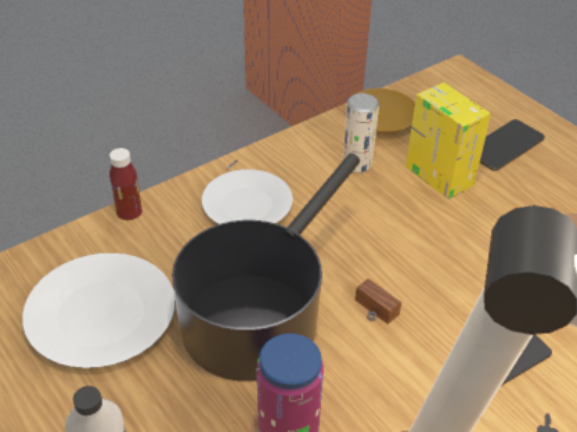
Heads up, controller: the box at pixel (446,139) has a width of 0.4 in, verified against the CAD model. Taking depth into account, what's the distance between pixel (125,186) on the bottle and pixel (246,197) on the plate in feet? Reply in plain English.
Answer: It comes to 0.7 feet.
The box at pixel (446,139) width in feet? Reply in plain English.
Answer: About 0.4 feet, going by the photo. Is 0.4 in a typo?
